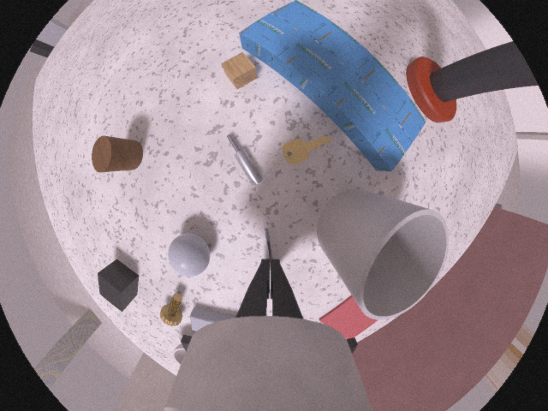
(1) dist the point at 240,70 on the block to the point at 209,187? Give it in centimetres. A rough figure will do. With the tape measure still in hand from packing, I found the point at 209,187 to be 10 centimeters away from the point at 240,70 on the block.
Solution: 10
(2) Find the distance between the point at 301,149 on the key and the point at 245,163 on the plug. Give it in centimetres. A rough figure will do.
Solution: 5
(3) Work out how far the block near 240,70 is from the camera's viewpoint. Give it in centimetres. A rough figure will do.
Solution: 11
